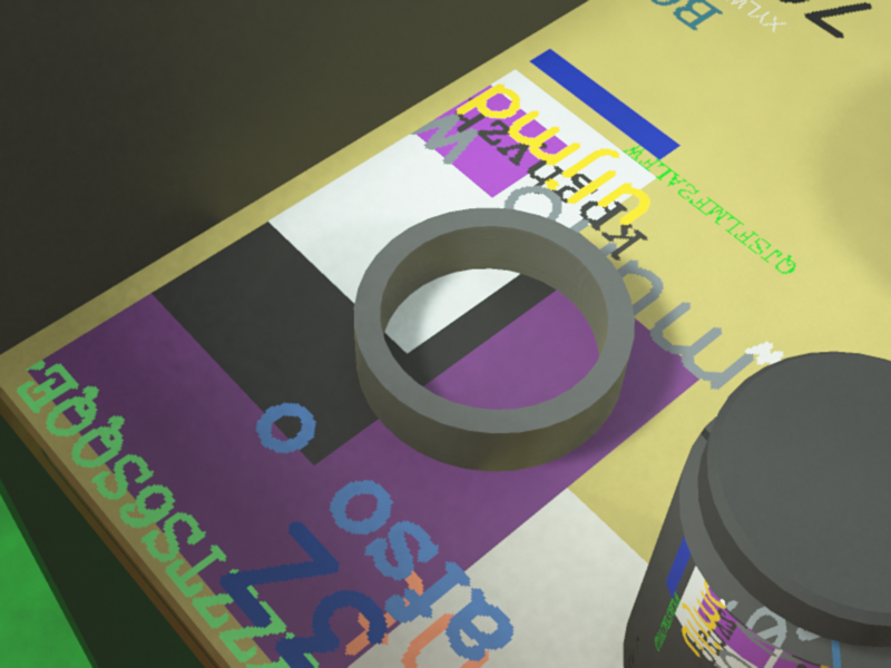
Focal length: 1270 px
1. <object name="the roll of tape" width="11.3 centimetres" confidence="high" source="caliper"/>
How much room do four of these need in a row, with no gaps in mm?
452 mm
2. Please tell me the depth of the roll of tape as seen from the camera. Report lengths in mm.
565 mm
